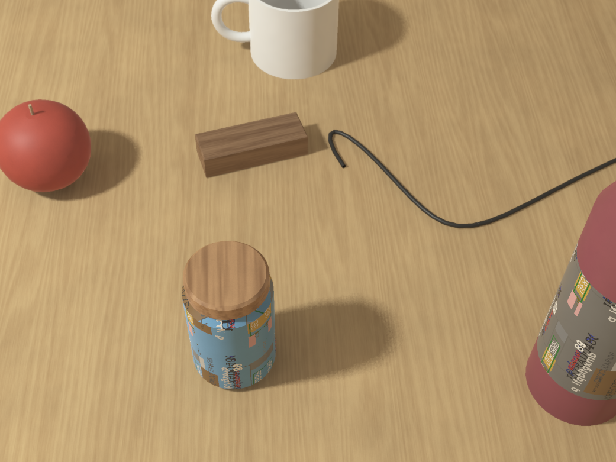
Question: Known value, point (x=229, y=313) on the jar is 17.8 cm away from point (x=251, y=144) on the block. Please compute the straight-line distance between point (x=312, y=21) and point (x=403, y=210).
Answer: 14.9 cm.

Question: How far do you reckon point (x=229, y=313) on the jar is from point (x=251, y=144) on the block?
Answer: 17.8 cm.

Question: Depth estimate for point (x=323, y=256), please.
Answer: 52.2 cm.

